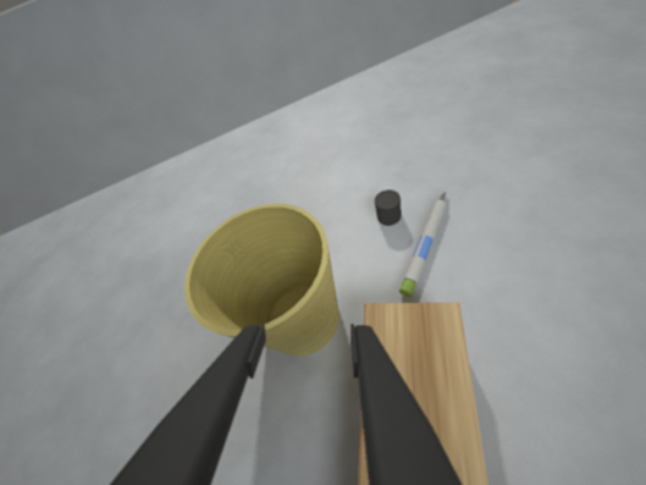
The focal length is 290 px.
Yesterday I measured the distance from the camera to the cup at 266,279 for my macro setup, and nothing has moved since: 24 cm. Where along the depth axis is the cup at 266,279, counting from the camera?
24 cm
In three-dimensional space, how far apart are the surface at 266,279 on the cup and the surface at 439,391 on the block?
14.8 cm
